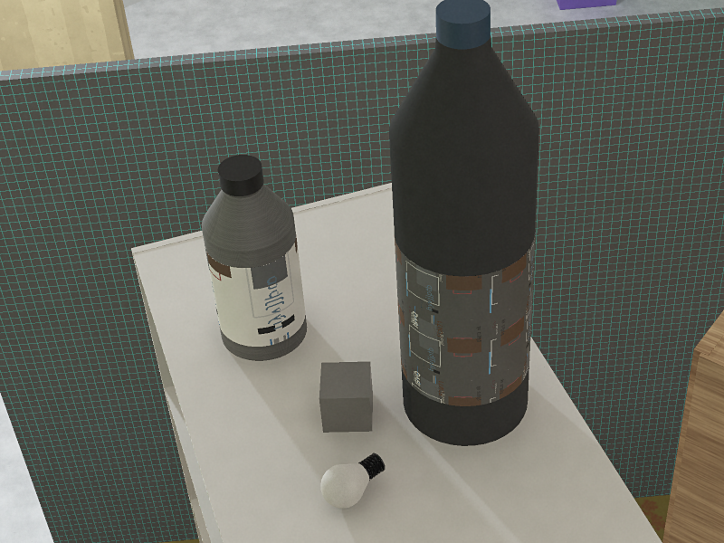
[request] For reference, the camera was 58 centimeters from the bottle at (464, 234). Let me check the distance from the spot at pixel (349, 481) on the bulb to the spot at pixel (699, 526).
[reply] about 29 centimeters
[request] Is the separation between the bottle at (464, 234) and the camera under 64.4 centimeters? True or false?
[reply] true
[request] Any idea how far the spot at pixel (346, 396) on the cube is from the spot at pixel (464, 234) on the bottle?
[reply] about 13.6 centimeters
